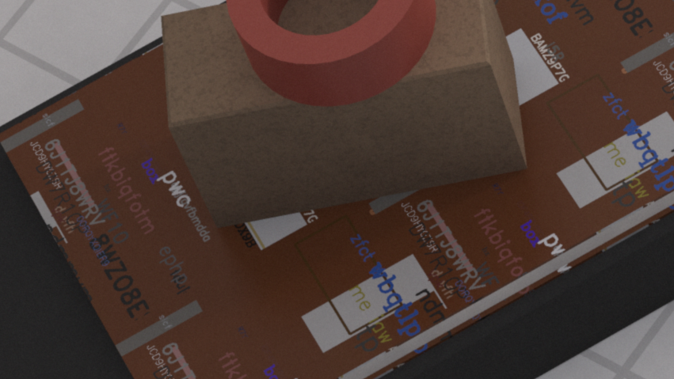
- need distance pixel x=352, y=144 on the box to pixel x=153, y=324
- 70 millimeters
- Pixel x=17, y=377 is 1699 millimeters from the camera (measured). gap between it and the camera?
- 1699 millimeters
